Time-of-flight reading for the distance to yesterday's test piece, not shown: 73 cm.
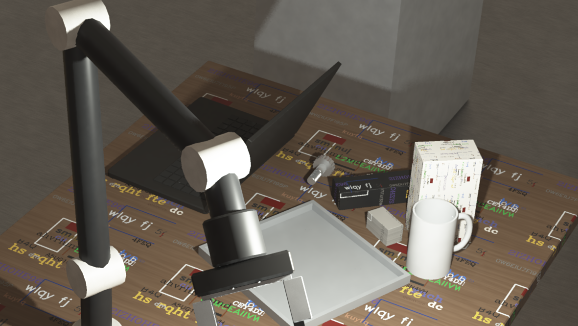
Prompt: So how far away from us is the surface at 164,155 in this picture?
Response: around 285 cm

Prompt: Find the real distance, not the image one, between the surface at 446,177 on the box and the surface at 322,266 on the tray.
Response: around 25 cm

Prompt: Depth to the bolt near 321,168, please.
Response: around 282 cm

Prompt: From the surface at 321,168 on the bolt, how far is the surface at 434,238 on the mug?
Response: around 33 cm

